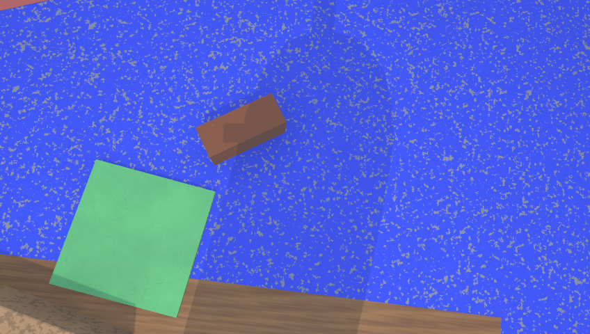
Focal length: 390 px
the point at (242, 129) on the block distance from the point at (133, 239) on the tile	12.3 cm
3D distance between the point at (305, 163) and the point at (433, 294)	15 cm
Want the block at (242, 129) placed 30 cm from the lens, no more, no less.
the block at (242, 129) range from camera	30.7 cm
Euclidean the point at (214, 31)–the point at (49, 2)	15 cm
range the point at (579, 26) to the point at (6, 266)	54.7 cm
